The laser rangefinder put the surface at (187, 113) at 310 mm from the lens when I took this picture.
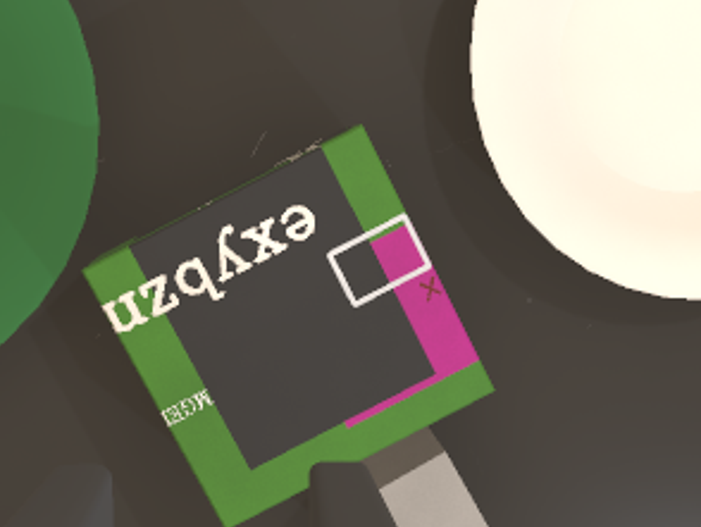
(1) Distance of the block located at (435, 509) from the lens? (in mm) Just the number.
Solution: 298
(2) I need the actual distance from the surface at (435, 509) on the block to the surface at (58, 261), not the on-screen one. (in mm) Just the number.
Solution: 136
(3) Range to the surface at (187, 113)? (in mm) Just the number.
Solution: 310
